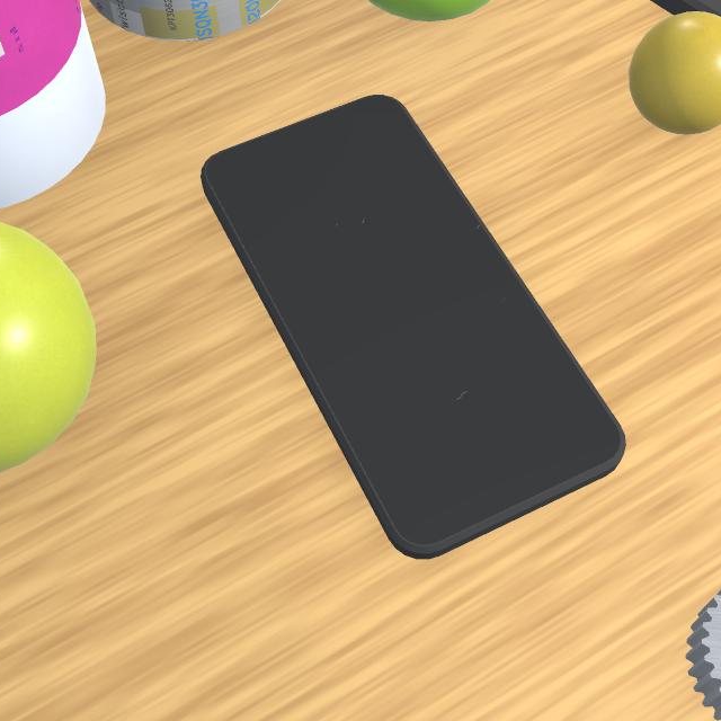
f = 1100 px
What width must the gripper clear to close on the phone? Just about 7.6 cm.
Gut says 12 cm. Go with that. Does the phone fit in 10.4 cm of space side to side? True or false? True.
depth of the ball Around 35 cm.
